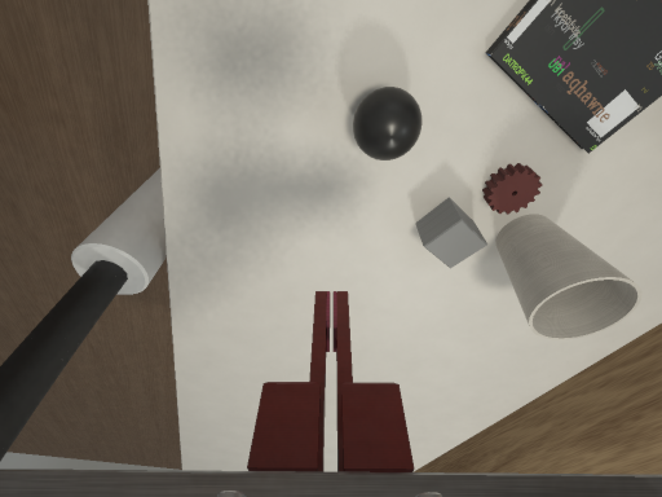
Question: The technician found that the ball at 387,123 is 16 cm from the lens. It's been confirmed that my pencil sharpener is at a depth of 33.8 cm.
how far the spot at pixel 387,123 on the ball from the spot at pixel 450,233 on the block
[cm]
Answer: About 9.6 cm

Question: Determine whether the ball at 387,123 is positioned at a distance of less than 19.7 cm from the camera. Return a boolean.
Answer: True

